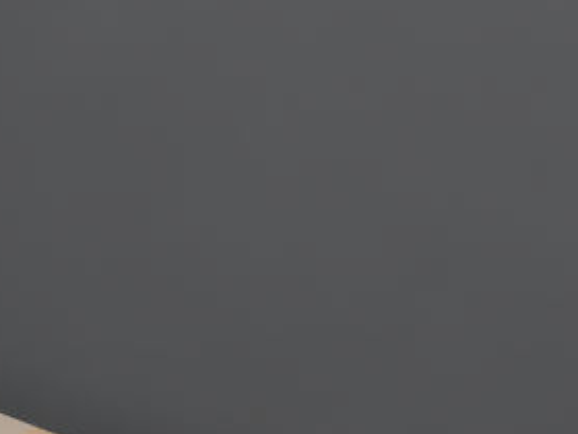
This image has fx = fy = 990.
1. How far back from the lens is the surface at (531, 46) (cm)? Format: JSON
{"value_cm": 18.6}
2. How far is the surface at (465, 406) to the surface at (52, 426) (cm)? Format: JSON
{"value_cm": 12.5}
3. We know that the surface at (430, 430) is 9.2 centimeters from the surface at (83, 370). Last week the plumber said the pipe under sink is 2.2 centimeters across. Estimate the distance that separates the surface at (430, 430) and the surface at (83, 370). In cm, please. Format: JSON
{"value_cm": 9.2}
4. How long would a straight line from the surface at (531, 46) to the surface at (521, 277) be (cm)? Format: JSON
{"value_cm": 5.5}
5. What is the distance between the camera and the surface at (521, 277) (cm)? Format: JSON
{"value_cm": 21.1}
